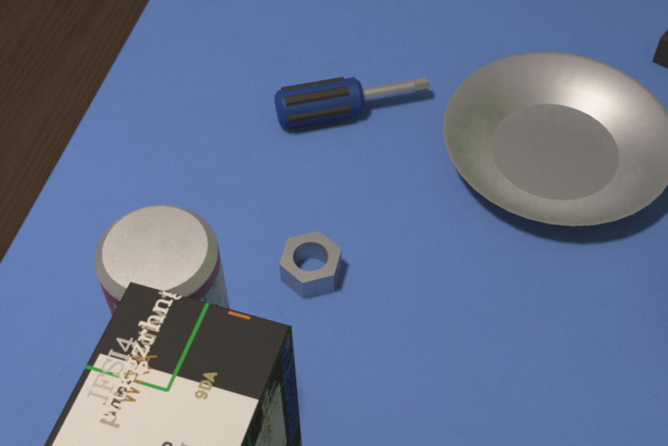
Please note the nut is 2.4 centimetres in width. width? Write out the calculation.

Physical span = 2.4 cm (your figure)
No estimate is needed, so the answer is 2.4 cm.
